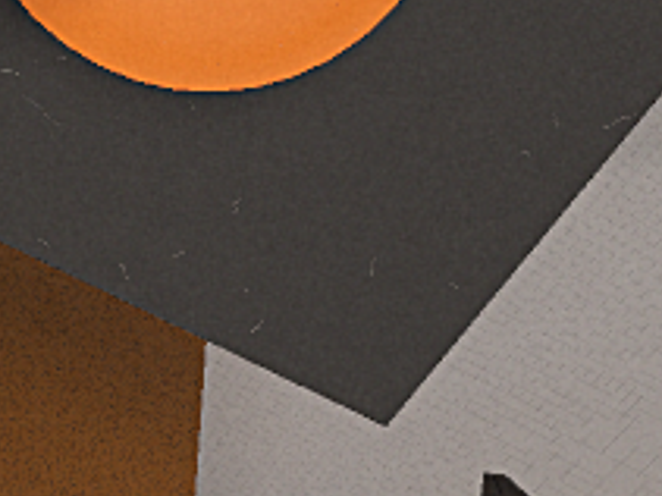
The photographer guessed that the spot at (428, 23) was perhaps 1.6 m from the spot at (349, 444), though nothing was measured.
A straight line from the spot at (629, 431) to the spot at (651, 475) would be 0.107 m long.
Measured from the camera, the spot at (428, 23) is 0.427 m away.
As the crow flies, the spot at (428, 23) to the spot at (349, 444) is 1.221 m.
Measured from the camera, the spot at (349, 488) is 1.617 m away.
